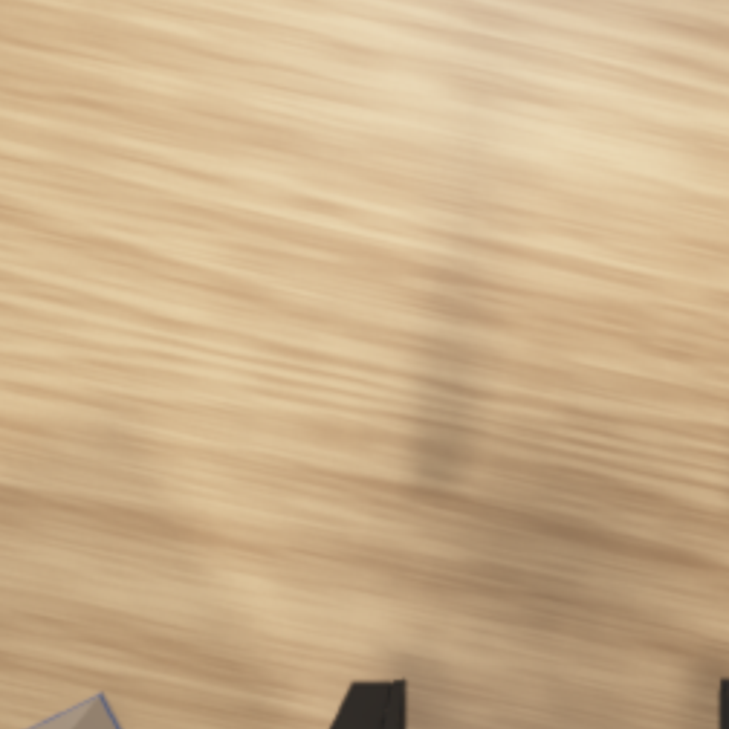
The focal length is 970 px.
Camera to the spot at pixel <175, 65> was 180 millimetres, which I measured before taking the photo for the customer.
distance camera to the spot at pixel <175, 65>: 180 millimetres
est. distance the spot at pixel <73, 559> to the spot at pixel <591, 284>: 110 millimetres
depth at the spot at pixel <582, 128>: 170 millimetres
